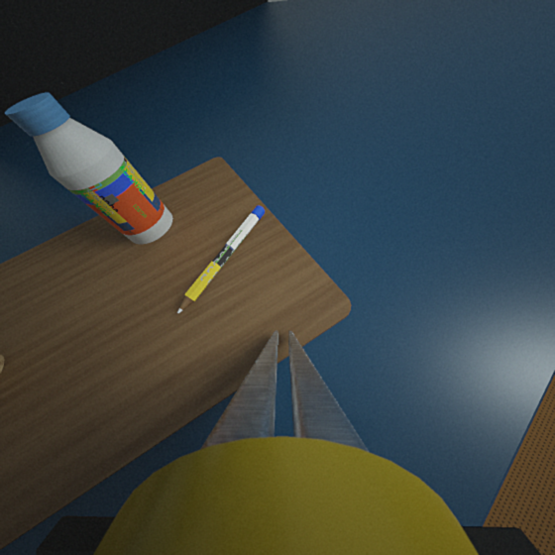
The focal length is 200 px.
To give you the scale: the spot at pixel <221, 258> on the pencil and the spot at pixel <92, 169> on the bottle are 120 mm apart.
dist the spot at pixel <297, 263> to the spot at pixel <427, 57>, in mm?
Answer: It comes to 464 mm.
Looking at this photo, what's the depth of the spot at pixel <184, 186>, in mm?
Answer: 271 mm.
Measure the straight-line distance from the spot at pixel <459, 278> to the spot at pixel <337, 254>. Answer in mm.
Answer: Straight line: 92 mm.
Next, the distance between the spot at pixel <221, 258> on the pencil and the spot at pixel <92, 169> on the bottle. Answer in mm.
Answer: According to the information above, 120 mm.
